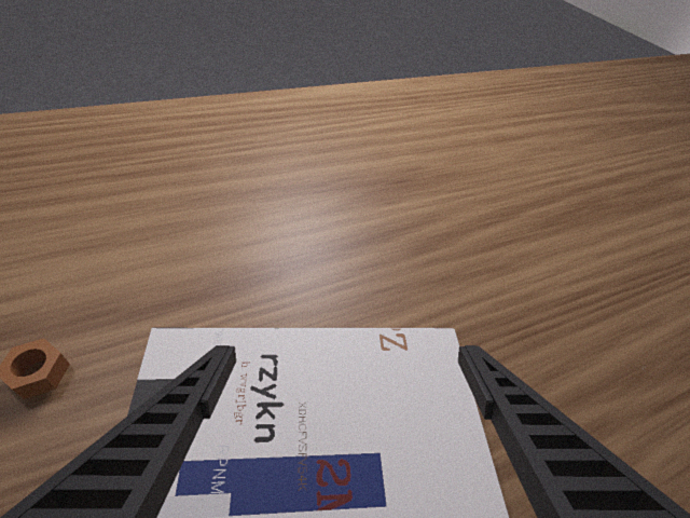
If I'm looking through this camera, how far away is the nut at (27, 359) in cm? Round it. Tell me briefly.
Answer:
The nut at (27, 359) is at a depth of 22 centimeters.
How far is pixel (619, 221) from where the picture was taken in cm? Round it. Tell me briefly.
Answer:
The distance between the lens and pixel (619, 221) is 38 centimeters.
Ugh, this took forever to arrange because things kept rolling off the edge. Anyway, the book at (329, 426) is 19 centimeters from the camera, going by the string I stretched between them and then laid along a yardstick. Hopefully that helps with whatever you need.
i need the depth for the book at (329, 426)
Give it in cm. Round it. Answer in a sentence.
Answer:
The range from the camera to the book at (329, 426) is 19 centimeters.
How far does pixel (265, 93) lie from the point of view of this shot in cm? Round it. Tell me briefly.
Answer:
The camera is separated from pixel (265, 93) by 46 centimeters.
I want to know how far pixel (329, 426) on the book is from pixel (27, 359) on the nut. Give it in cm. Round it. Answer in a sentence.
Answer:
Measured point to point, pixel (329, 426) on the book and pixel (27, 359) on the nut are 17 centimeters apart.
